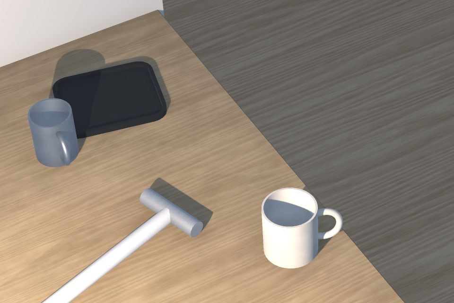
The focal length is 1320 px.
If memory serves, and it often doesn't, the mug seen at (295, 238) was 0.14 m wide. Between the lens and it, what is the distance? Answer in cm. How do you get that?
Actual size ≈ 11.1 cm
Opposite edges: (263, 199), (318, 249)
Size in the image = √((318 − 263)² + (249 − 199)²) = 74 px
Depth = focal length × actual size ÷ size in the image = 1320 × 11.1 ÷ 74 = 198.0 cm
